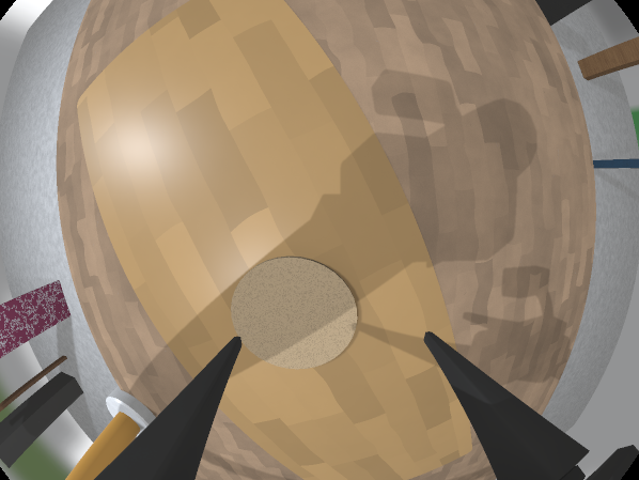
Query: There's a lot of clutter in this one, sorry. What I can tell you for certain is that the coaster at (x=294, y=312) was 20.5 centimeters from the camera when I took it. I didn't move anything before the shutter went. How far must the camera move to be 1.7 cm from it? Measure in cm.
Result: 18.8 cm
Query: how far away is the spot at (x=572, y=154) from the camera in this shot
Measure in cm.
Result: Roughly 18 cm
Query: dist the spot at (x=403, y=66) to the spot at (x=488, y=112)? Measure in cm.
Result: Roughly 9.9 cm
